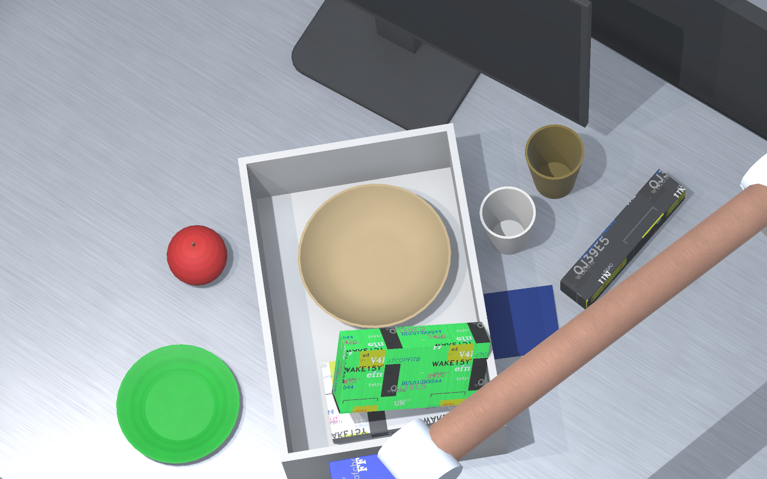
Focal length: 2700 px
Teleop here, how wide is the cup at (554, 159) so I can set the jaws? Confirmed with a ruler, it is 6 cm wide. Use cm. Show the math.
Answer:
Physical size = 6.0 cm, as given
No estimate is needed, so the answer is 6.0 cm.
